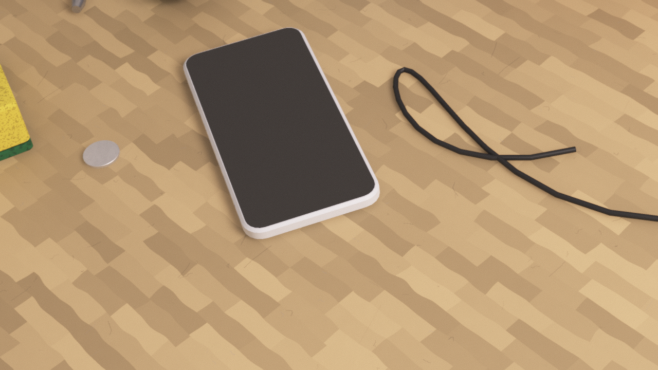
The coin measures 0.8 inches across.
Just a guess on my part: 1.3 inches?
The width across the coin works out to 0.8 inches.
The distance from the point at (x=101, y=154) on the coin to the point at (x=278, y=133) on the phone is 4.1 inches.
